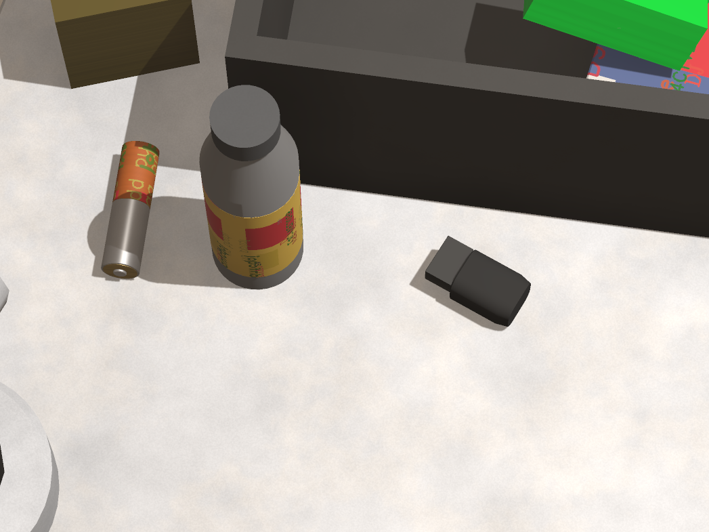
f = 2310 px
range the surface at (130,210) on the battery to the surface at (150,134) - 5.3cm.
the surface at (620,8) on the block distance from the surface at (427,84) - 12.1cm.
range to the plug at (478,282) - 108.1cm.
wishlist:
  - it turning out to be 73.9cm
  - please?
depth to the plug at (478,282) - 108.1cm.
